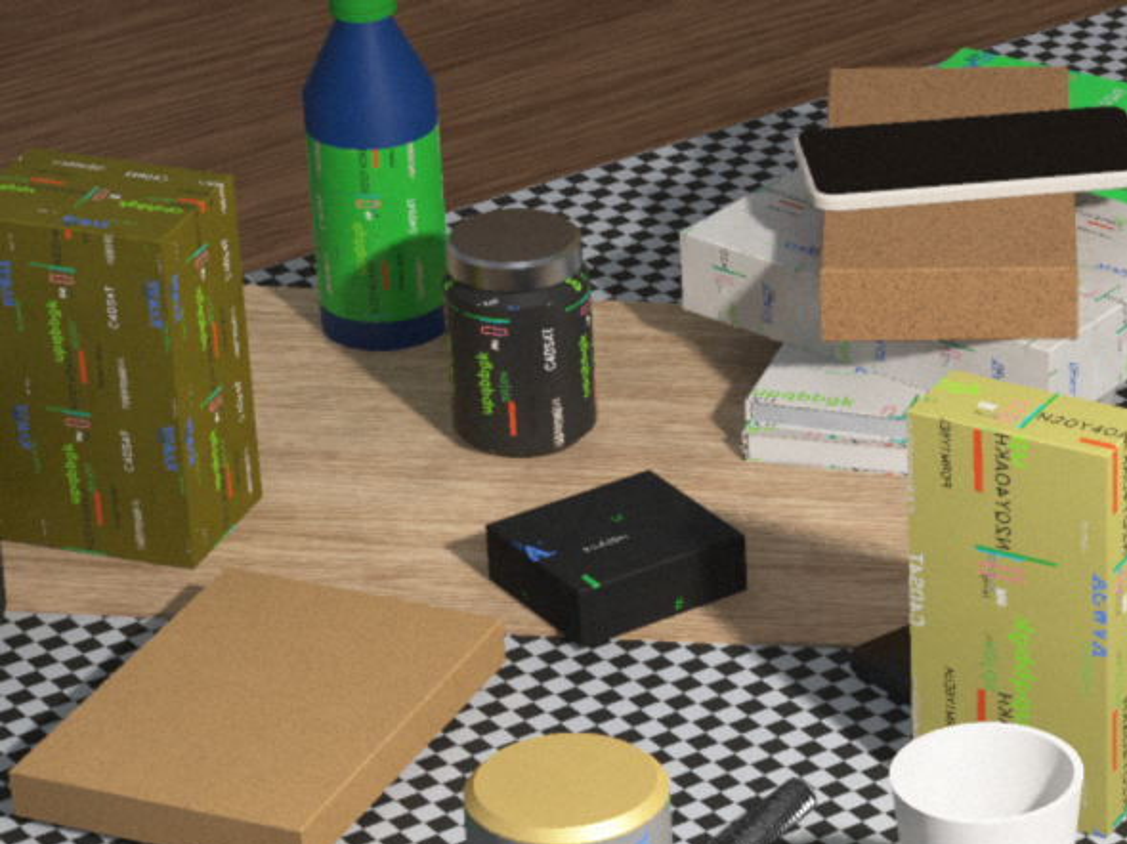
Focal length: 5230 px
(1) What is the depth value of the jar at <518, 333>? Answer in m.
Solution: 2.28 m, roughly.
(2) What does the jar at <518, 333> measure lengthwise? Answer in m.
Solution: Somewhere around 0.11 m.
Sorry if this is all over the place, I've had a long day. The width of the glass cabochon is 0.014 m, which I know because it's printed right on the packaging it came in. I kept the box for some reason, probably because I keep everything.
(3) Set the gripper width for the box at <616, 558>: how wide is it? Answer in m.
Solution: Just about 0.09 m.
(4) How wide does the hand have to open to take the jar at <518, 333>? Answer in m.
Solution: I'd estimate 0.06 m.
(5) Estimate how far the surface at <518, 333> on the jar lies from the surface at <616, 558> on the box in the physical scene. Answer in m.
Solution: My estimate is 0.15 m.
